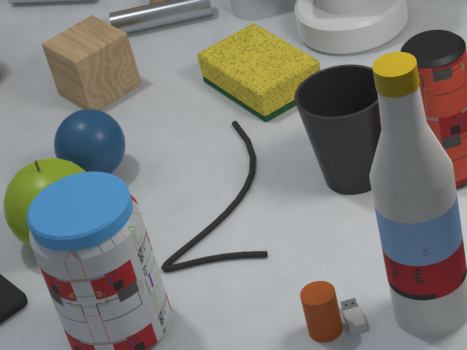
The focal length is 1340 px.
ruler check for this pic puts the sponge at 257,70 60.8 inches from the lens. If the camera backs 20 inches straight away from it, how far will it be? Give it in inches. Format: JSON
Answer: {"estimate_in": 80.8}
